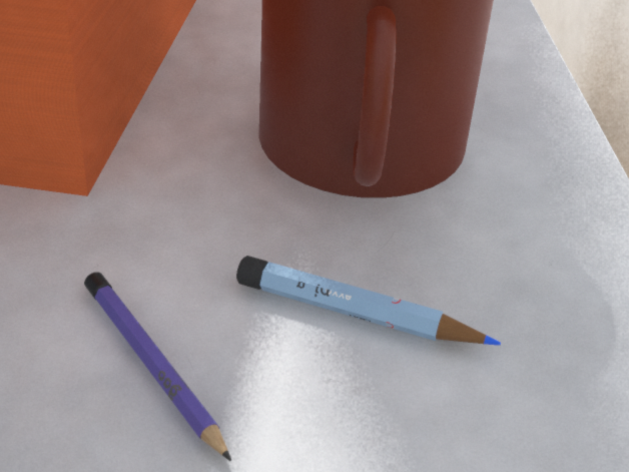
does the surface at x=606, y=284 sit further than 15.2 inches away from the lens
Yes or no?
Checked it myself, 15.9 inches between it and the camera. yes
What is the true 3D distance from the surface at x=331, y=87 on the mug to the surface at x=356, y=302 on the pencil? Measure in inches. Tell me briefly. Straight line: 3.8 inches.
